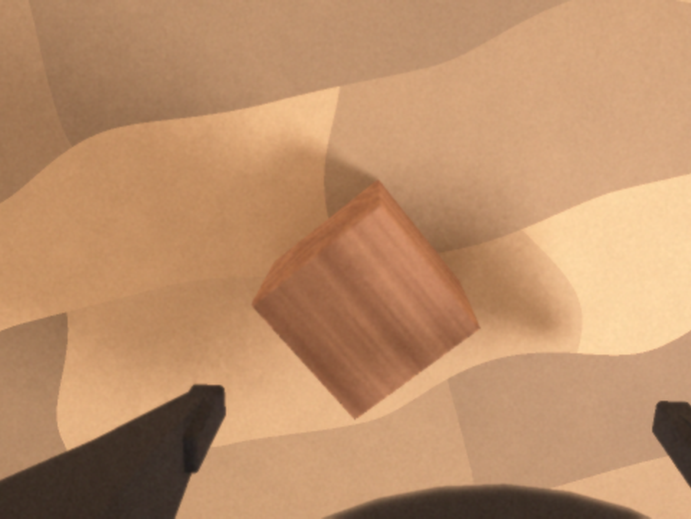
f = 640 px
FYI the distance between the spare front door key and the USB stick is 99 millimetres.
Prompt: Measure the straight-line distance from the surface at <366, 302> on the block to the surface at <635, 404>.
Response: 81 millimetres

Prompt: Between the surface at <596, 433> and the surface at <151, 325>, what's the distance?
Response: 111 millimetres

